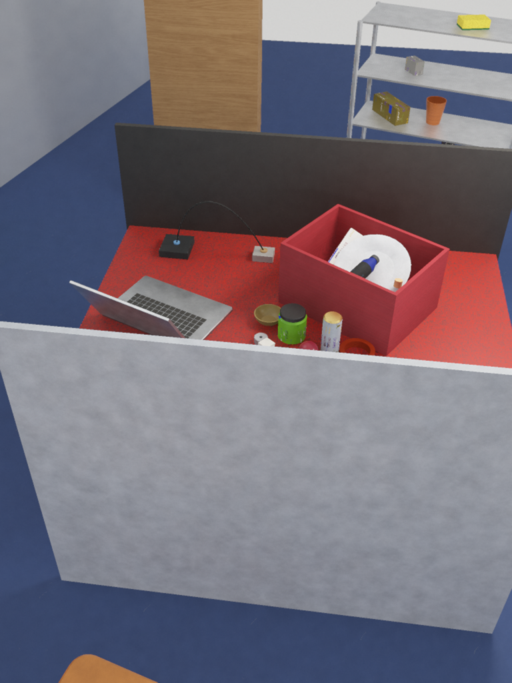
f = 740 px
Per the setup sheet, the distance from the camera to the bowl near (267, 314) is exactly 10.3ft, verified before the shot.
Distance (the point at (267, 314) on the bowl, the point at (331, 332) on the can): 1.3ft
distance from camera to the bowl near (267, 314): 10.3ft
